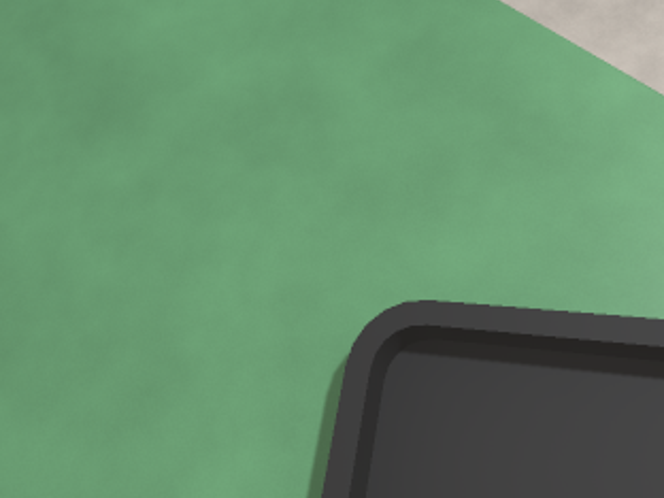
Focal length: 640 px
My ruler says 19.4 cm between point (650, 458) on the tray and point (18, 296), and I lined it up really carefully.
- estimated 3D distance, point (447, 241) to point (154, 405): 9.6 cm
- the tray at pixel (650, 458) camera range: 14.2 cm
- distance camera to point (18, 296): 22.2 cm
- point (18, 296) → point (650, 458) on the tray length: 19.4 cm
